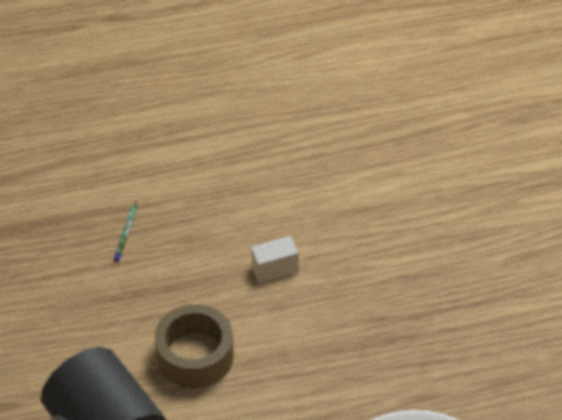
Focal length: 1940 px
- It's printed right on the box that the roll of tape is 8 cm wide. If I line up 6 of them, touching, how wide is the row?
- 48 cm
